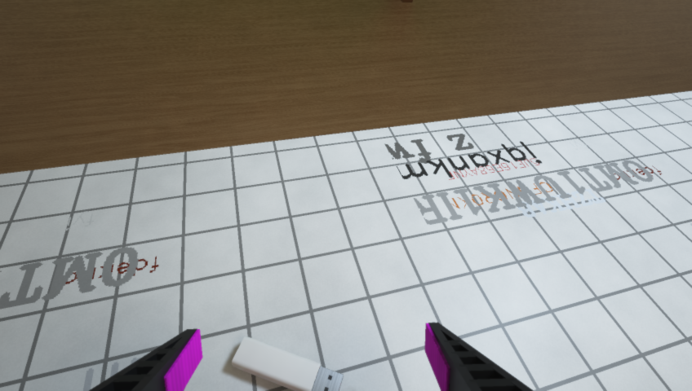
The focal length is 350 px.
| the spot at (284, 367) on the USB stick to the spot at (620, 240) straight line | 235 mm |
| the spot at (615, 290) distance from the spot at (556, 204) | 68 mm |
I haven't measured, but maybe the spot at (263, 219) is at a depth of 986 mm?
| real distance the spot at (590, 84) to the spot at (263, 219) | 2114 mm |
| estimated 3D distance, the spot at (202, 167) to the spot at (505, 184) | 229 mm |
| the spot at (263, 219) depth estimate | 227 mm |
